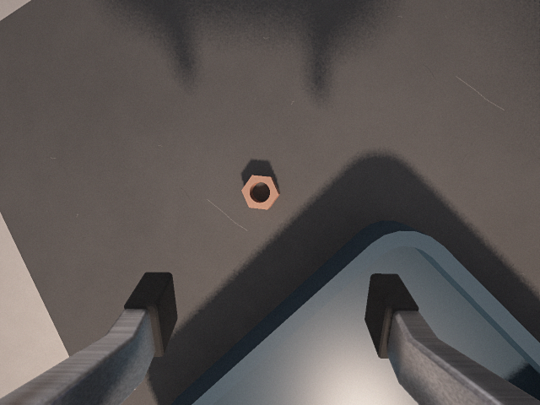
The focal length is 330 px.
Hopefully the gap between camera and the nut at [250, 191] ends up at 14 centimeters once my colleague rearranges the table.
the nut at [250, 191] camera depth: 19.5 centimeters.
